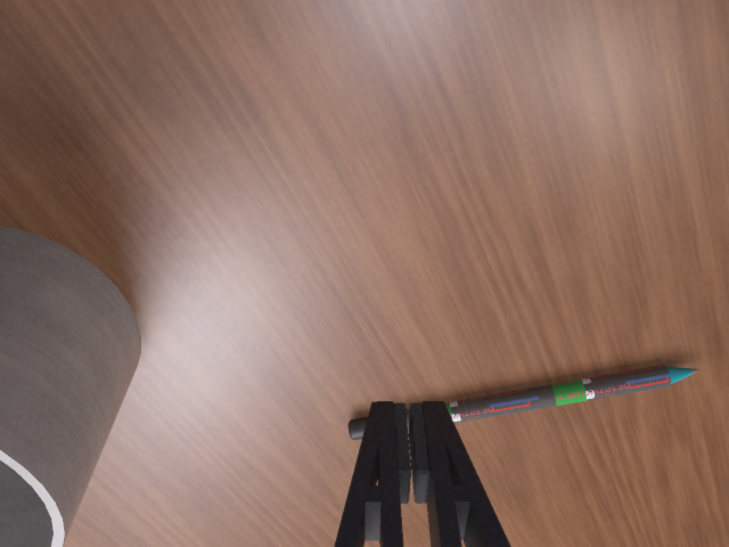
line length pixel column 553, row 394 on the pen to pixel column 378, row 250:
0.096 metres
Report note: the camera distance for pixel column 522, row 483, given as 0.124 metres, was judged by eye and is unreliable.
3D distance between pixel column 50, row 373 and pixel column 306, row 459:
0.131 metres
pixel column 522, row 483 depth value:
0.289 metres
